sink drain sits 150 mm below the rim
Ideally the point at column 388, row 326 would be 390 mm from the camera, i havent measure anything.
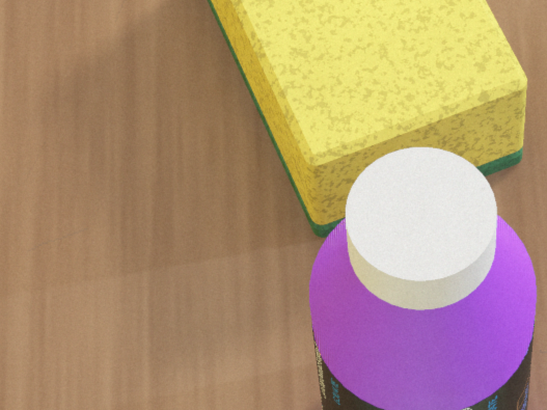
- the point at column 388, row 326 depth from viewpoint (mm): 439
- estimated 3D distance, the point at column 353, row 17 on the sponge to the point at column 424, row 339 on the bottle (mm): 124
